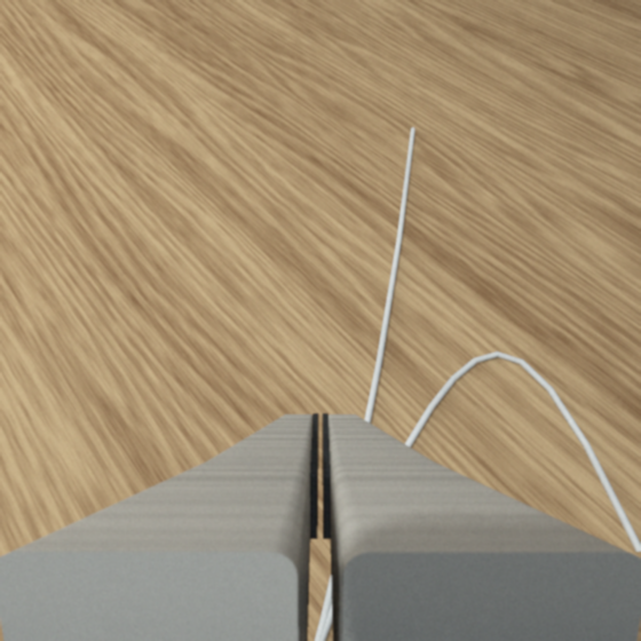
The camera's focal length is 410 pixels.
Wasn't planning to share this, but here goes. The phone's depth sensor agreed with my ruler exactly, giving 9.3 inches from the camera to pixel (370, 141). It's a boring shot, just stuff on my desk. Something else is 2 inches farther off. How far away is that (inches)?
11.3 inches
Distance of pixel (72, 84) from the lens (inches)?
10.1 inches
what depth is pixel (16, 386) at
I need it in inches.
6.2 inches
